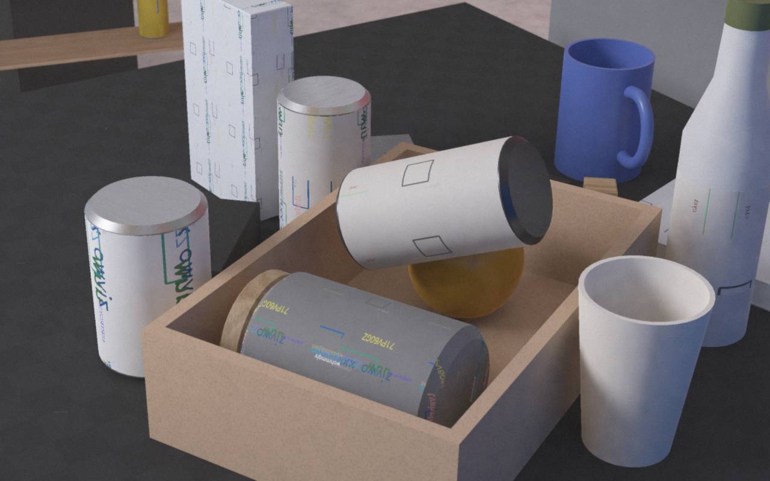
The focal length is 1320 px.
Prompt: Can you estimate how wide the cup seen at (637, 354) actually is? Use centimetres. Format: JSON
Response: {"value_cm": 6.4}

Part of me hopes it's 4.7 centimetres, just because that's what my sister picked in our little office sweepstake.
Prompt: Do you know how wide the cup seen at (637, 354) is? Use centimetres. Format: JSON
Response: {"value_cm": 6.4}

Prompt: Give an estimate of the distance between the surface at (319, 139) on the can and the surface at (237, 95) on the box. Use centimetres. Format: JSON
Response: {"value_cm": 10.1}

